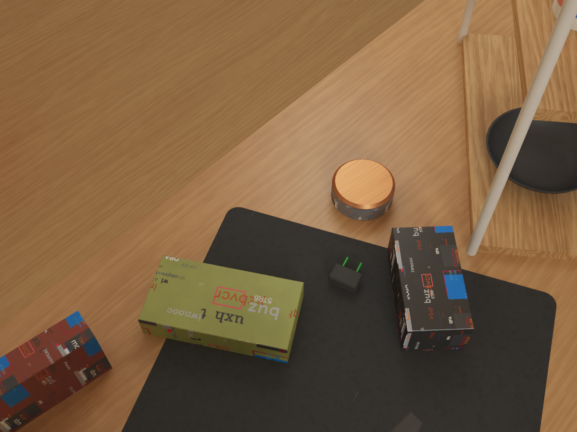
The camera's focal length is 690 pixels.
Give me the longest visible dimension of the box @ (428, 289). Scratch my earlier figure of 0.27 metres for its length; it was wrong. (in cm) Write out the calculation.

Distance from the camera ≈ 82.8 cm
Opposite edges: (421, 227), (439, 349)
Apparent span = √((439 - 421)² + (349 - 227)²) = 123 px
True span = distance from the camera × apparent span / focal length = 82.8 × 123 / 690 = 14.8 cm
